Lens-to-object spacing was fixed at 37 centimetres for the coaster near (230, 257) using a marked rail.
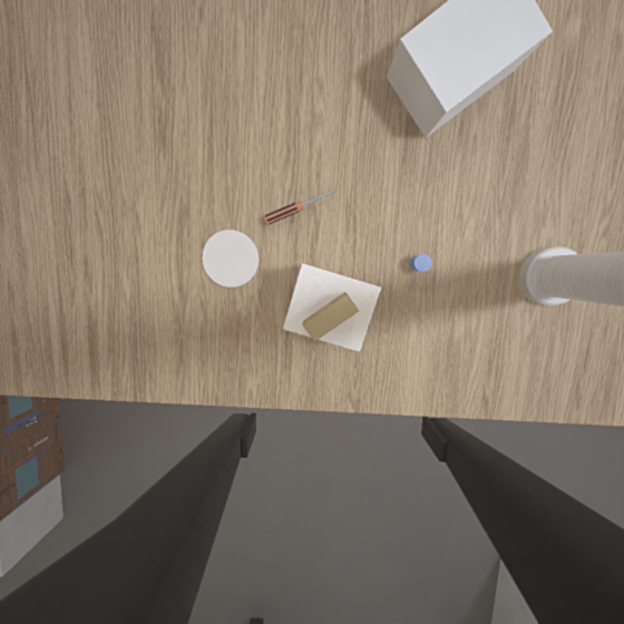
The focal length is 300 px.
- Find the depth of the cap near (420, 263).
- 35.1 centimetres
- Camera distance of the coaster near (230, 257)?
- 37 centimetres
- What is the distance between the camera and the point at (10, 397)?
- 78.5 centimetres
